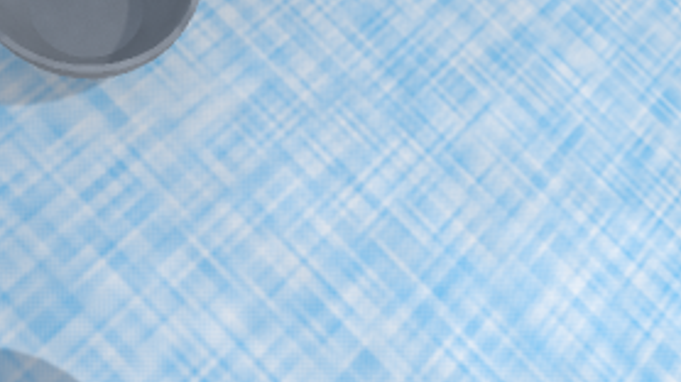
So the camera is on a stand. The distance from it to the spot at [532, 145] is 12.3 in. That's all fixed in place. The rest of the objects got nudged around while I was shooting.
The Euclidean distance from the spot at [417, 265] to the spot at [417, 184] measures 1.3 in.
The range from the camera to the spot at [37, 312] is 8.7 in.
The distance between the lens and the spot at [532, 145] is 12.3 in.
